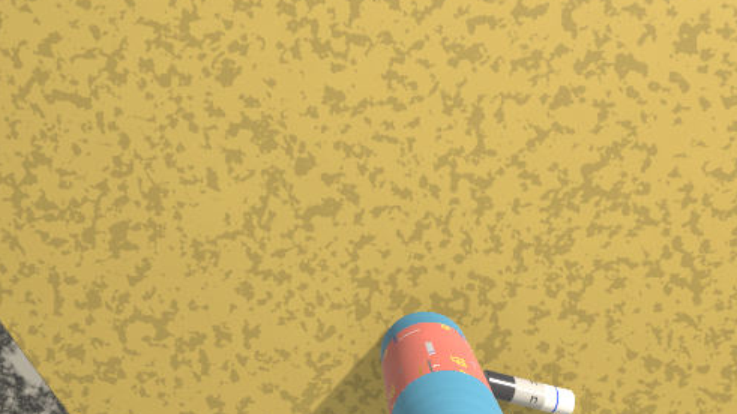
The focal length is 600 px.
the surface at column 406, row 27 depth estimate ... 31 cm
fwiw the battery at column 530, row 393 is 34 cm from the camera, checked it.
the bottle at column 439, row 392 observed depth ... 26 cm
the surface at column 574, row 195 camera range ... 33 cm
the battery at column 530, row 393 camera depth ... 34 cm
